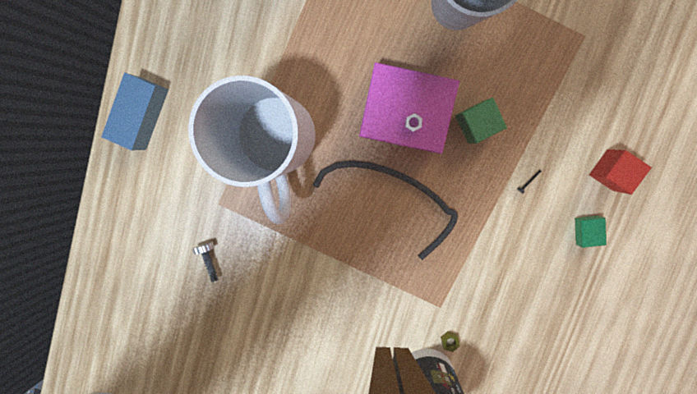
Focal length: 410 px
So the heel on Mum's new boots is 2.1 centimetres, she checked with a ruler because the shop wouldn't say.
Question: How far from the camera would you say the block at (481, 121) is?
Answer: 35 centimetres, roughly.

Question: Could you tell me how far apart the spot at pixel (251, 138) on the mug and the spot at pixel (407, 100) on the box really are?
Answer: Around 14.7 centimetres, point to point.

